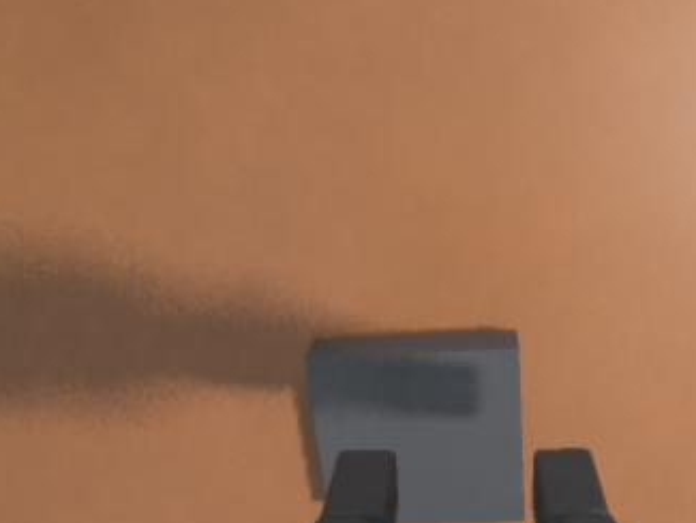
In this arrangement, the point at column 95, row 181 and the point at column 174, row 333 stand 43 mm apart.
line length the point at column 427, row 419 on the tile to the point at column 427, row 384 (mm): 10
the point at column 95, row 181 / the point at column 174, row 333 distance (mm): 43
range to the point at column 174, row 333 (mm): 176
